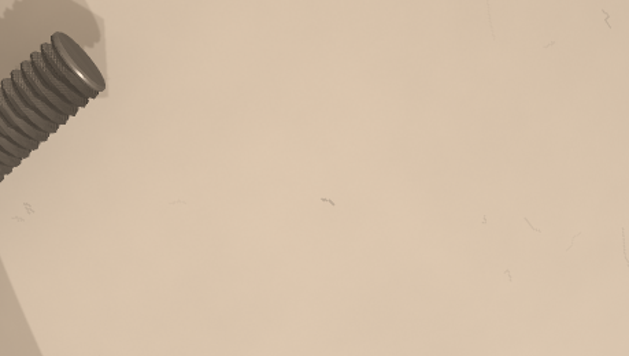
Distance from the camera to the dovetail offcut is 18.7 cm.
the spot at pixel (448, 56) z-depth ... 17.1 cm
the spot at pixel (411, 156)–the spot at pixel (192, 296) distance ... 7.8 cm
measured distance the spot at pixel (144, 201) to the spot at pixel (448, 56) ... 9.8 cm
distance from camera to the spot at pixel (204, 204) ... 17.1 cm
